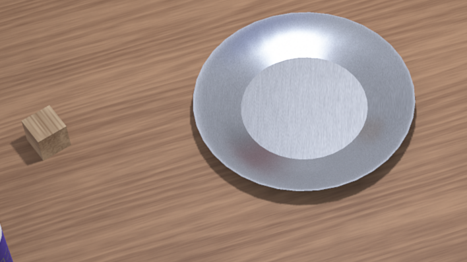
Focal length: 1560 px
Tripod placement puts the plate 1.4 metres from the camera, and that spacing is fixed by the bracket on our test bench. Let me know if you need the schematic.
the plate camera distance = 1.4 metres.
